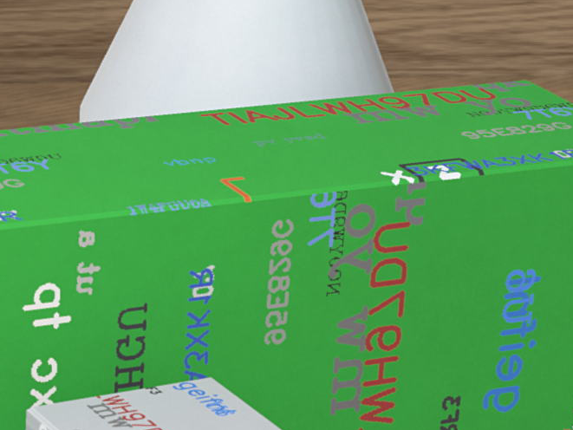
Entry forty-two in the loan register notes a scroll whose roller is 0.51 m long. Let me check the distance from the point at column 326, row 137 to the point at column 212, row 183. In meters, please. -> ~0.041 m
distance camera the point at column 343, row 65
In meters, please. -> ~0.601 m
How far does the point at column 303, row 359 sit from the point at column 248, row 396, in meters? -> ~0.013 m
